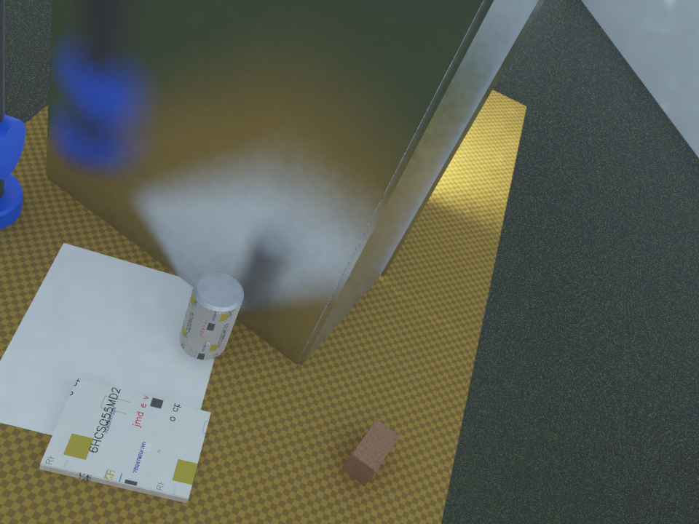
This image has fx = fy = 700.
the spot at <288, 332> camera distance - 1000 mm.
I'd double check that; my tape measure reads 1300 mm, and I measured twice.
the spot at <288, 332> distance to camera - 1300 mm.
